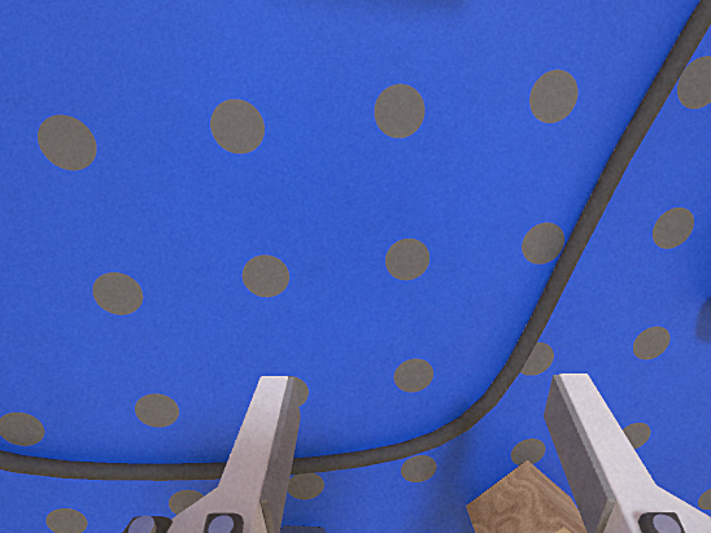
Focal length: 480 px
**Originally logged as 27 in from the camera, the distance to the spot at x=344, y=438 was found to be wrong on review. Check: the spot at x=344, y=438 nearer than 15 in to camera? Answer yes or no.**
Yes.

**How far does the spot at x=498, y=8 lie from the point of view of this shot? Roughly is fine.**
6 in.

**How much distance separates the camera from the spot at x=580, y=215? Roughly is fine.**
7 in.

